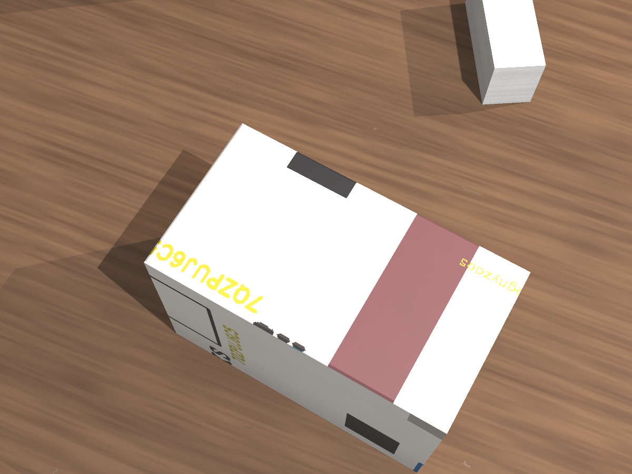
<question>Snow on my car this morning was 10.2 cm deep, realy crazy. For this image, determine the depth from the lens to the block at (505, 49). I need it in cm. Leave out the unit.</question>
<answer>39.9</answer>
